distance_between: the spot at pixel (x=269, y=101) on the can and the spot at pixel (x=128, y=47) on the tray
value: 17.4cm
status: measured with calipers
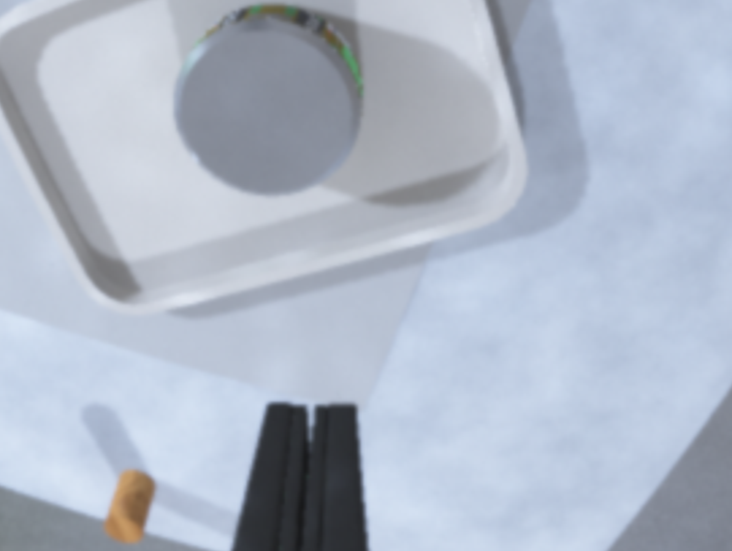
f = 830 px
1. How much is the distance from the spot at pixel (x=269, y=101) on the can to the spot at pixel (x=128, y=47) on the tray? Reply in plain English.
It comes to 17.4cm.
